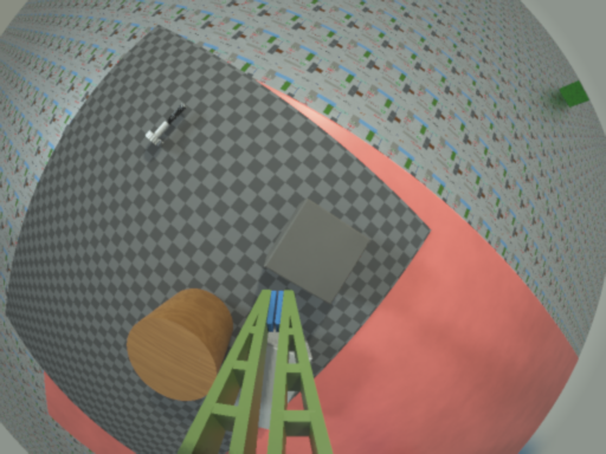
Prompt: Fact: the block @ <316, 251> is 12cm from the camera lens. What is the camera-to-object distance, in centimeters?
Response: 12 centimetres

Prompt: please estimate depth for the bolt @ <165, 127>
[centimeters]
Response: About 13.9 centimetres

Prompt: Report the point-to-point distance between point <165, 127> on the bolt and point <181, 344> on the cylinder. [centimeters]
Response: About 14 centimetres

